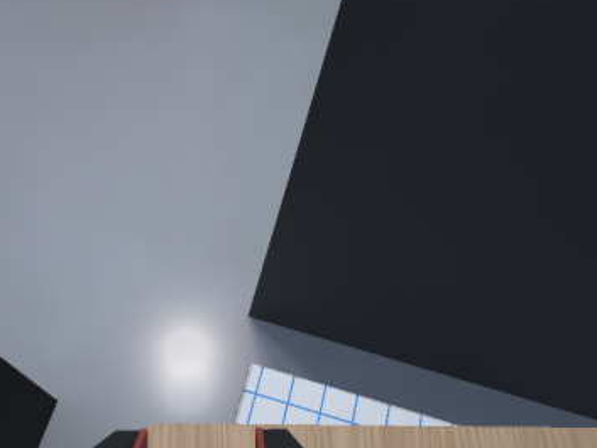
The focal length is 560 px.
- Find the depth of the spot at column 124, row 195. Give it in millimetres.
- The spot at column 124, row 195 sits about 1280 mm away.
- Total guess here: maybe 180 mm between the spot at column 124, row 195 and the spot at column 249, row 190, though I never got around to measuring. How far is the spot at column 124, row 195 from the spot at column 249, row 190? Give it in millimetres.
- That's roughly 295 mm.
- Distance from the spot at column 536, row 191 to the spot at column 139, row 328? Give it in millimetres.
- Looks like 823 mm.
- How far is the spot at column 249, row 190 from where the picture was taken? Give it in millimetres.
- It's about 1343 mm away.
